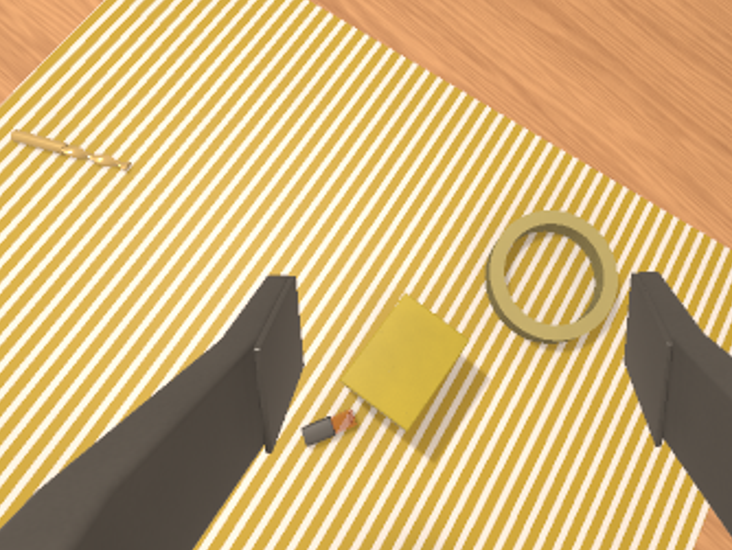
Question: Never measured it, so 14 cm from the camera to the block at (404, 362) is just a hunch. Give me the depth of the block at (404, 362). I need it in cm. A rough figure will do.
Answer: 44

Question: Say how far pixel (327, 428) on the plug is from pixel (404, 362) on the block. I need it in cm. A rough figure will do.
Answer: 9

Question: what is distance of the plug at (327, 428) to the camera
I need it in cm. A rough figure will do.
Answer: 50

